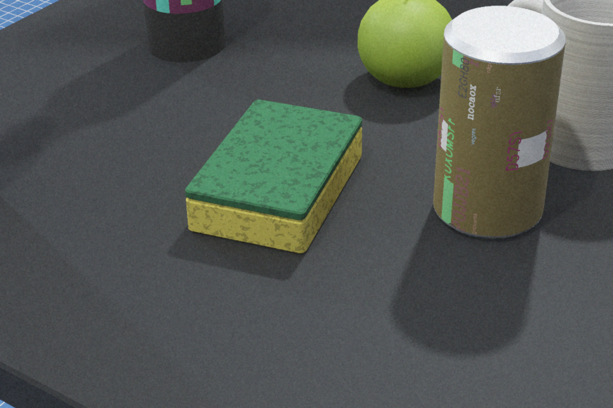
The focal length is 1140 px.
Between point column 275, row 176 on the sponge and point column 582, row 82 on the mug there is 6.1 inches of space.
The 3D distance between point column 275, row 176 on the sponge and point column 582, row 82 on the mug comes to 6.1 inches.
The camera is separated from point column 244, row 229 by 20.5 inches.
